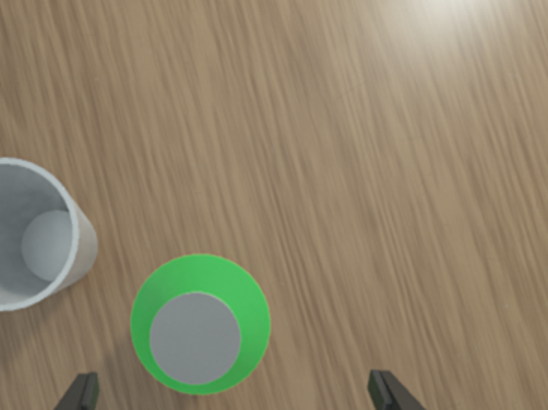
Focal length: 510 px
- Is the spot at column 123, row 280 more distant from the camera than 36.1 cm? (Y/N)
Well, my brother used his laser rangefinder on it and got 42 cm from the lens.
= Y.
